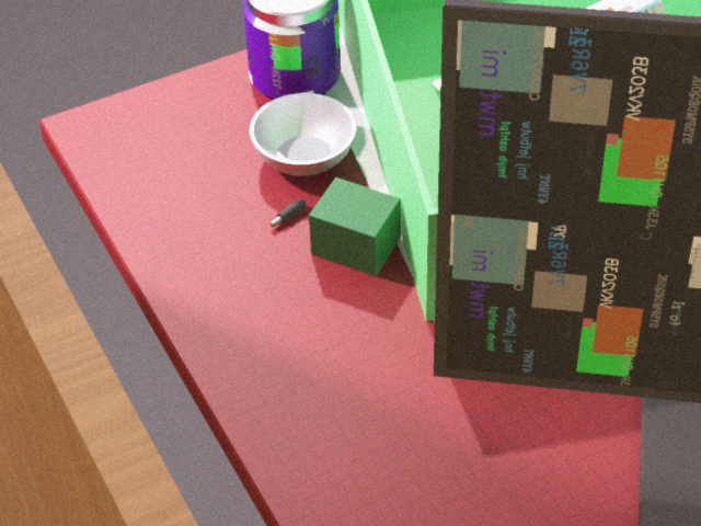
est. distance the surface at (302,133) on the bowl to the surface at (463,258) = 420 mm
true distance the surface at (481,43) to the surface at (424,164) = 490 mm
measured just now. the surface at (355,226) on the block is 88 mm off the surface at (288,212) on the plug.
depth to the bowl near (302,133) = 1405 mm
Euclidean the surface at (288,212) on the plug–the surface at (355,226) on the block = 88 mm
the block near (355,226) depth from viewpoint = 1264 mm
